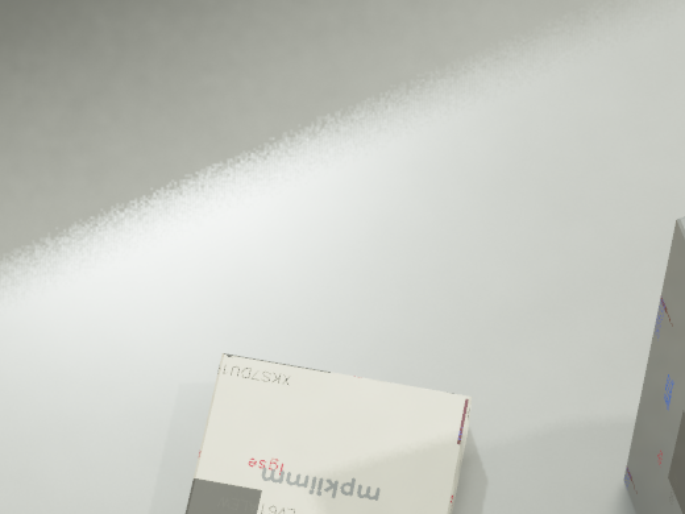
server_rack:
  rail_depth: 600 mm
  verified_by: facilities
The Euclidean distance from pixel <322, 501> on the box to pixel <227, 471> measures 31 mm.
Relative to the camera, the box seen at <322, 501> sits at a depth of 1029 mm.
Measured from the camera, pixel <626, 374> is 1074 mm away.
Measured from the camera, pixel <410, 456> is 1036 mm away.
